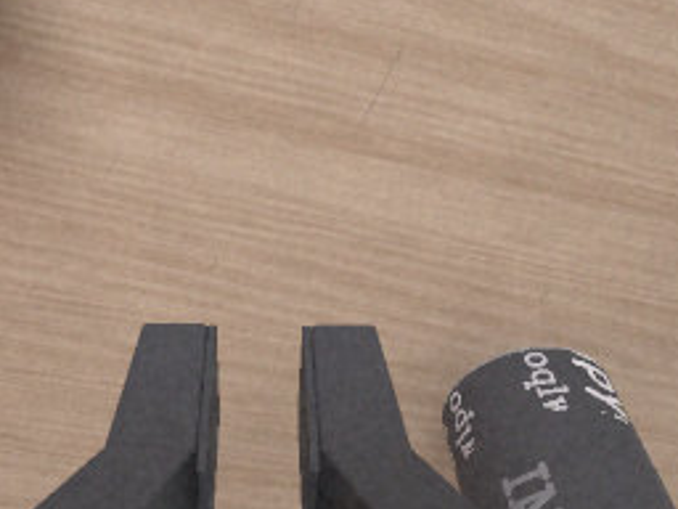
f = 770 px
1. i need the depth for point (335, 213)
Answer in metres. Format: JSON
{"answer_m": 0.204}
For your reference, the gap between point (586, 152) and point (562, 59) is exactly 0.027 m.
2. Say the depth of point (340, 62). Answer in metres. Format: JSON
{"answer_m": 0.179}
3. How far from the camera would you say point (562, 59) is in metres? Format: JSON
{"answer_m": 0.185}
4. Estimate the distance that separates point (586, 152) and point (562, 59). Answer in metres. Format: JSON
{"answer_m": 0.027}
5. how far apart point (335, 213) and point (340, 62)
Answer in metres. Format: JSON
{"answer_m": 0.041}
